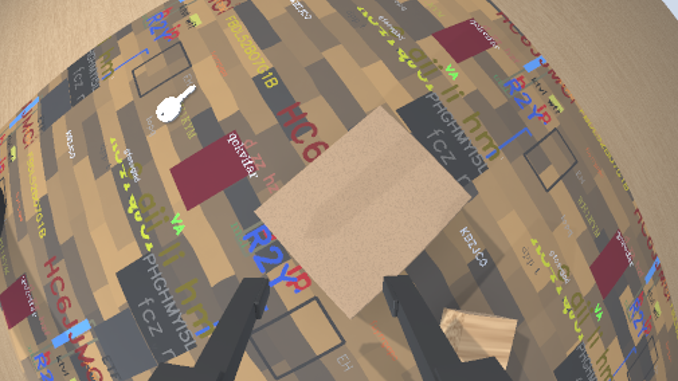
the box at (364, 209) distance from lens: 7.6in
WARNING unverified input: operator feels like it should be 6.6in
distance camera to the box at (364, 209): 7.6in
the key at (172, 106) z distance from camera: 10.5in
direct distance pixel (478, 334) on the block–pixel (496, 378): 5.1in
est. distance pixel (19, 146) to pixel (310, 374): 16.6in
